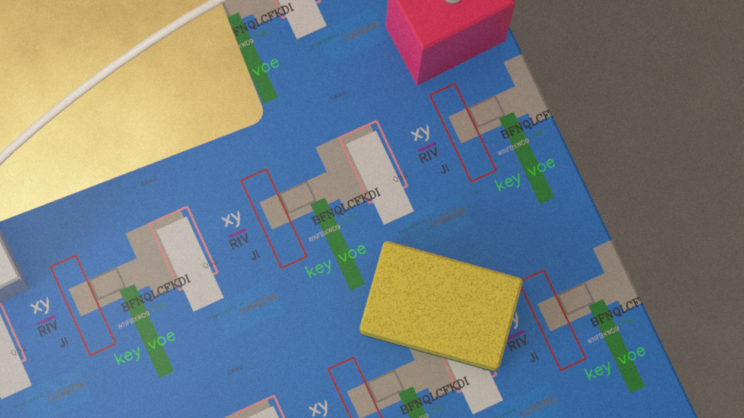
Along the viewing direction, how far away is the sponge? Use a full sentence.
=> Seen from the camera, the sponge lies at a depth of 229 centimetres.
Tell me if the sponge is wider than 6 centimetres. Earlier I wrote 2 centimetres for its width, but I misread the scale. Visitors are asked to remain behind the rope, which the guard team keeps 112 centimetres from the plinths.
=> Yes
